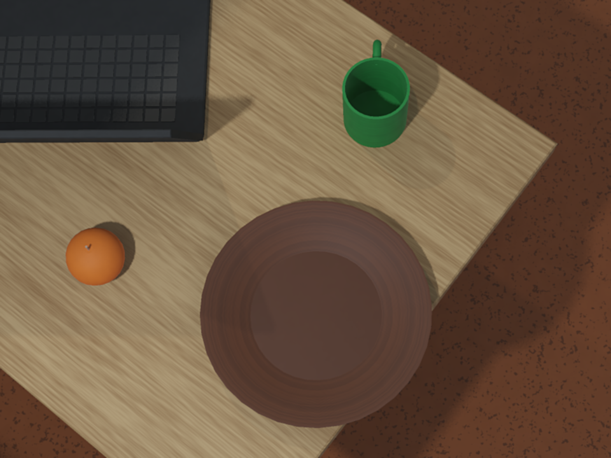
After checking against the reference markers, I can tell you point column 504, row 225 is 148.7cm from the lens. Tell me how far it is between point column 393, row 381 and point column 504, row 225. 67.1cm
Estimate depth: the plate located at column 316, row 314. The camera is 89.8cm from the plate located at column 316, row 314.
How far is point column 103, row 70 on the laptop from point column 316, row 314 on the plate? 30.6cm
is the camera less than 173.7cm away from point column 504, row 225 yes
